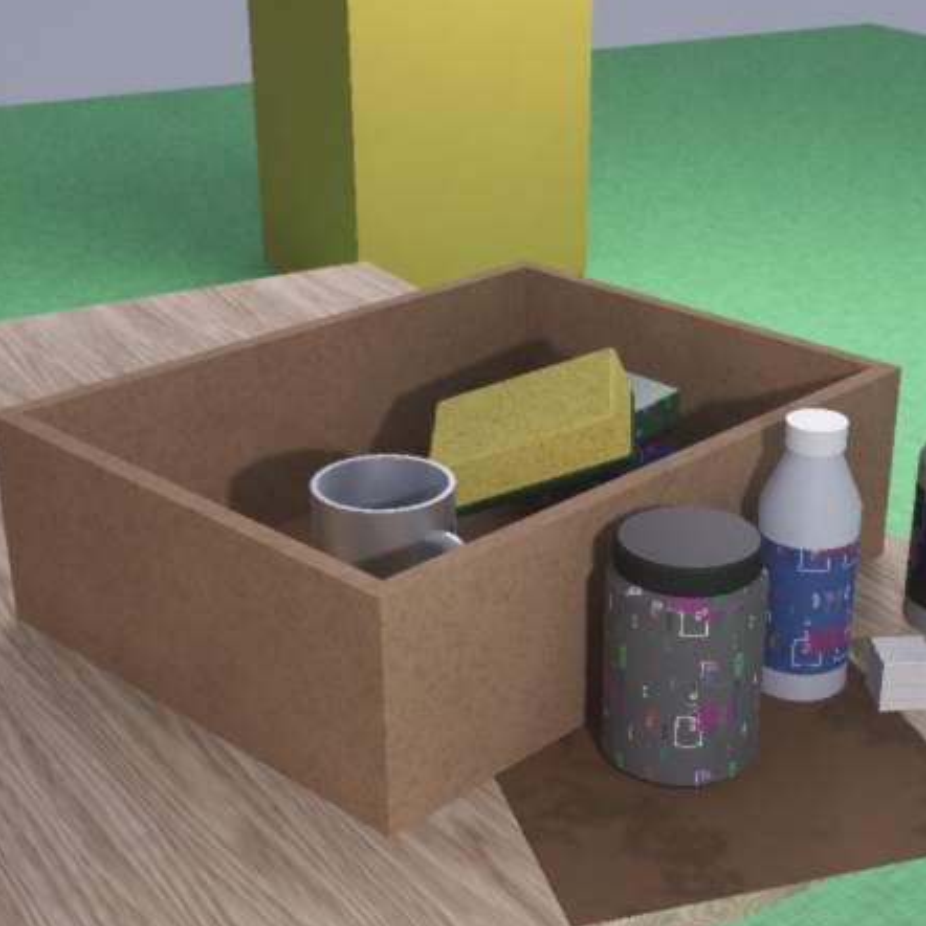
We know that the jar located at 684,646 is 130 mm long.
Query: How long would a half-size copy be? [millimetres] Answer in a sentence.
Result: That would be 65 mm.
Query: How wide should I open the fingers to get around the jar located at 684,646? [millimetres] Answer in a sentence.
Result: The true width of the jar located at 684,646 is 73 mm.
